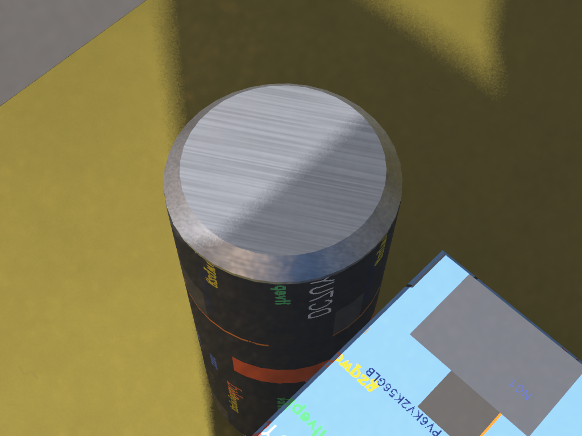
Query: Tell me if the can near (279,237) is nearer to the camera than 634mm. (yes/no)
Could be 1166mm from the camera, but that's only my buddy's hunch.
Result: yes
